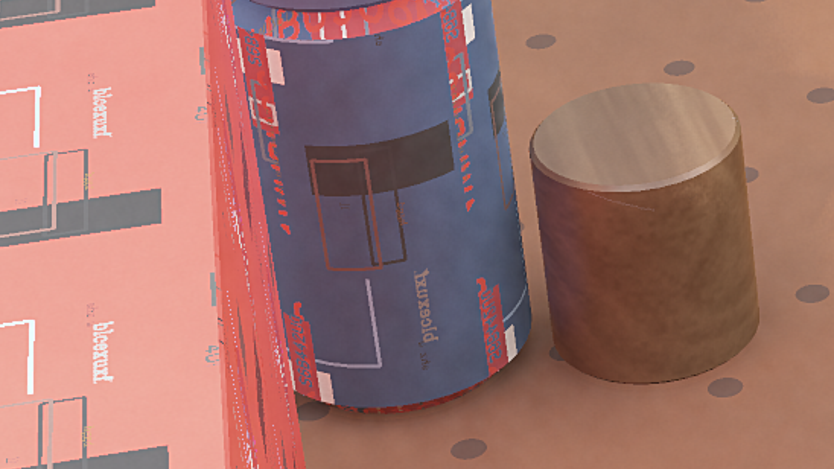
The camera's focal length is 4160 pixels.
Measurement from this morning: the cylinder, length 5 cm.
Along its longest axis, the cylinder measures 5 cm.
